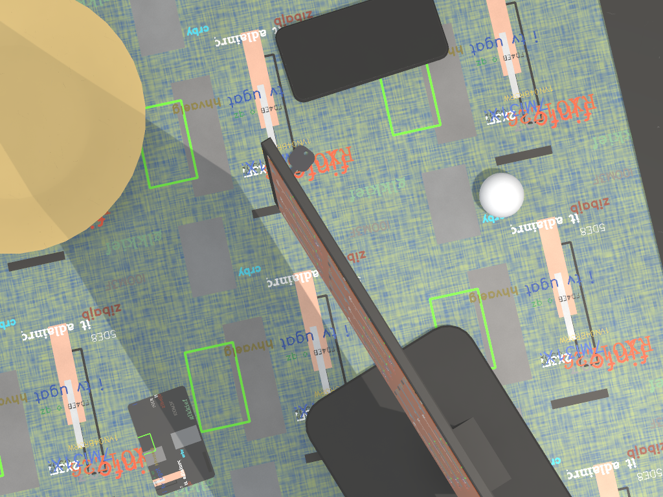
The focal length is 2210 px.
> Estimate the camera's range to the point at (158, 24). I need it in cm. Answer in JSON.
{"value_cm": 200}
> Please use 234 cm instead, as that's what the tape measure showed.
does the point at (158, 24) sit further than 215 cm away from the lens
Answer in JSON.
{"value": true}
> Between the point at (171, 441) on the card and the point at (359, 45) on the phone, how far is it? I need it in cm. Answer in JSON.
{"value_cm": 46}
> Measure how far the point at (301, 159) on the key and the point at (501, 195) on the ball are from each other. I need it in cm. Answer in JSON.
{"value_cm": 22}
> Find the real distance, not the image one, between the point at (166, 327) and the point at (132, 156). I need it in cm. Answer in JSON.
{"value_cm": 18}
